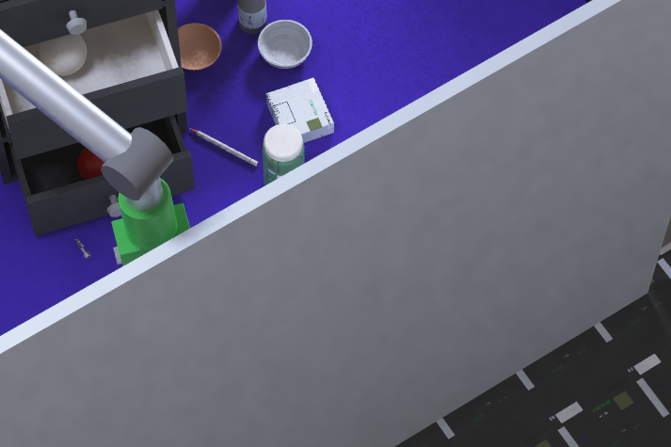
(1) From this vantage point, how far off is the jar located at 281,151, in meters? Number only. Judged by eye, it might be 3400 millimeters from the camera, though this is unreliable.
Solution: 3.46
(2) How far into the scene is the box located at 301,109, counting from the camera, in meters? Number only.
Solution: 3.61
